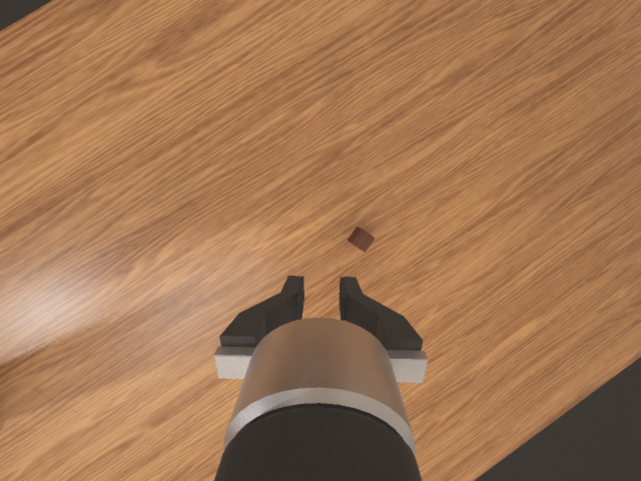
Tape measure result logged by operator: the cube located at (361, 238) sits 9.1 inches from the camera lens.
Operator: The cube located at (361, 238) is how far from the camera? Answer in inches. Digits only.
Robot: 9.1
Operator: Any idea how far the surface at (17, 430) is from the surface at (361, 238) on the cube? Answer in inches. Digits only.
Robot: 14.3
